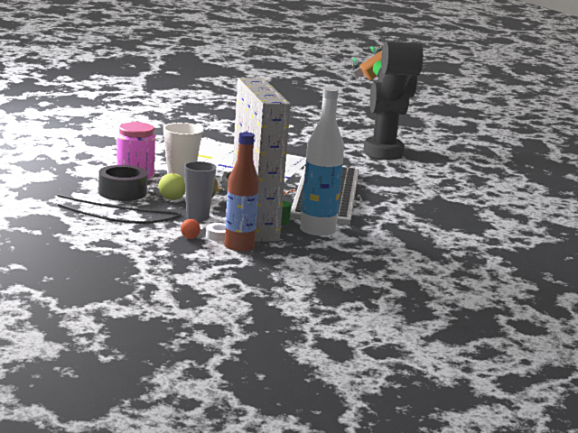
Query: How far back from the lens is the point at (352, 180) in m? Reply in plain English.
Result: The point at (352, 180) has a depth from the camera of 2.58 metres.
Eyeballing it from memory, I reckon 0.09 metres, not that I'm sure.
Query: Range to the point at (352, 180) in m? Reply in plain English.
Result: The distance from the camera to the point at (352, 180) is 2.58 metres.
